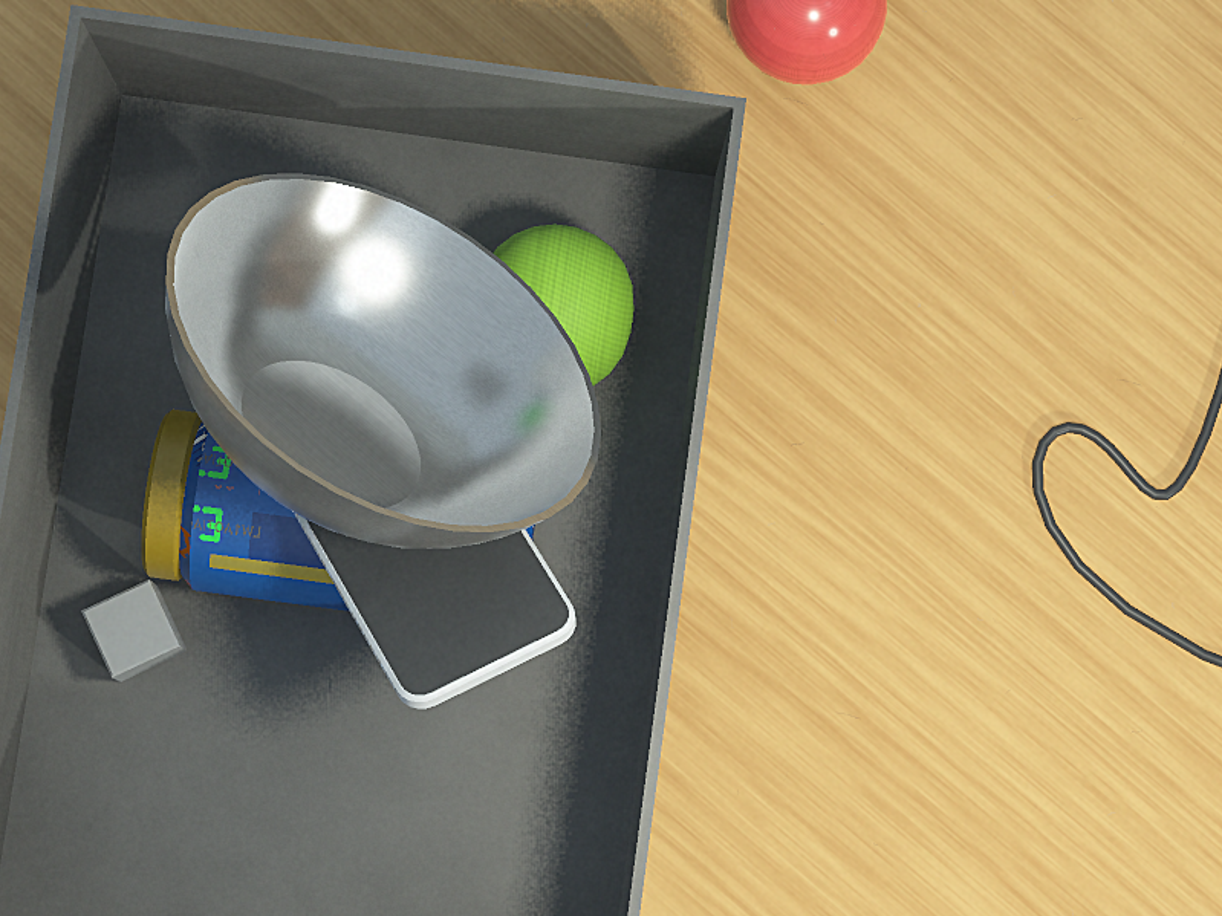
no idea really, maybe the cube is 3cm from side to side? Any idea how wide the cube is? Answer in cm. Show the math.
Depth ≈ 120.9 cm
Endpoints: (97, 647), (170, 614)
Span in the image = √((170 - 97)² + (647 - 614)²) = 80 px
Focal length ≈ 3020 px
True span = depth × span in the image / focal length = 120.9 × 80 / 3020 = 3.2 cm
